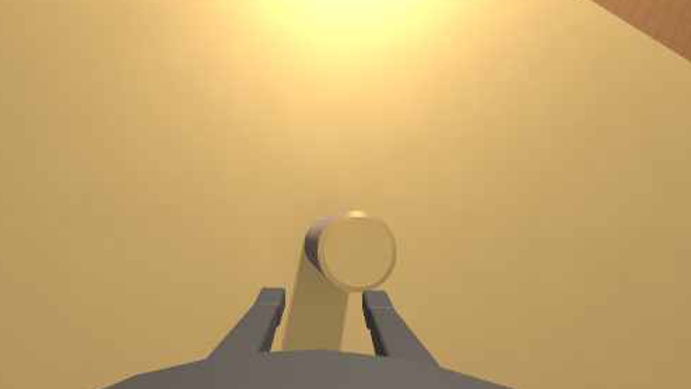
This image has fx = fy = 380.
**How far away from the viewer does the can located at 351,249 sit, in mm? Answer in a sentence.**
The camera is separated from the can located at 351,249 by 247 millimetres.

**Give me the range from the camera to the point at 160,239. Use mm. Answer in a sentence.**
The camera is separated from the point at 160,239 by 350 millimetres.

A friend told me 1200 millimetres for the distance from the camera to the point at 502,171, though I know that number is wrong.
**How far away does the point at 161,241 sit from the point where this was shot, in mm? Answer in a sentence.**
The point at 161,241 is at a depth of 350 millimetres.

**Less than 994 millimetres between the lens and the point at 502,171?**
yes

